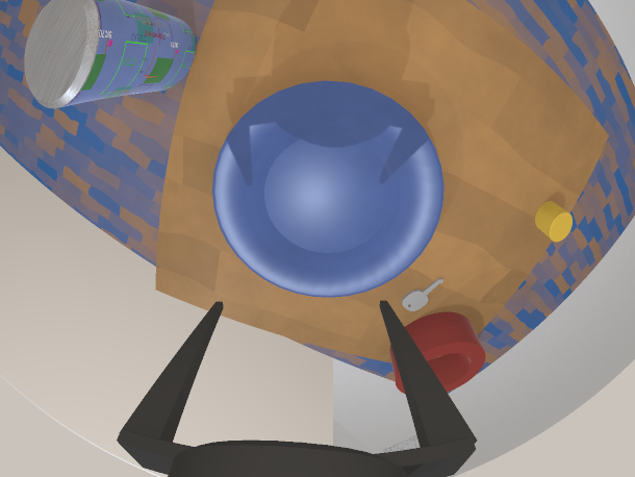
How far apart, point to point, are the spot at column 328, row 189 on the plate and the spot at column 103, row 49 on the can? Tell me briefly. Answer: Straight line: 191 millimeters.
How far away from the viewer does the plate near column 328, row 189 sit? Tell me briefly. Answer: Close to 236 millimeters.
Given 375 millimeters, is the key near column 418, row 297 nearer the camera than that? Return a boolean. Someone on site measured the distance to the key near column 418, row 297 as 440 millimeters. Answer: False.
